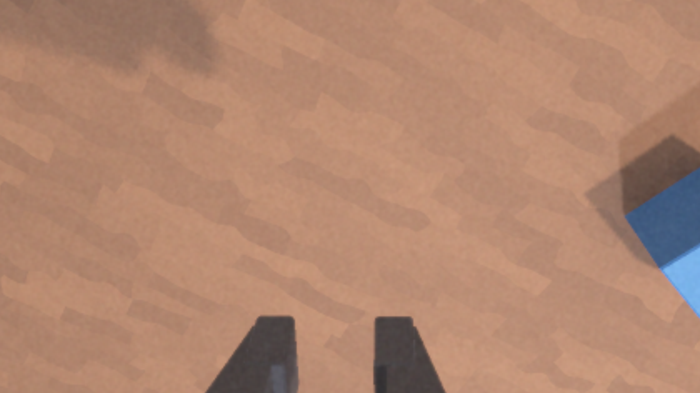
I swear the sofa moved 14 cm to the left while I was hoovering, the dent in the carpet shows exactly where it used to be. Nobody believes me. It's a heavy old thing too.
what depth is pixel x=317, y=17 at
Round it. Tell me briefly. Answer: Depth: 22 cm.
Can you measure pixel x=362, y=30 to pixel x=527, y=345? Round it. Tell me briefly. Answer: 16 cm
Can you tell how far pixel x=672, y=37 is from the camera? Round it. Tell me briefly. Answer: Looks like 21 cm.
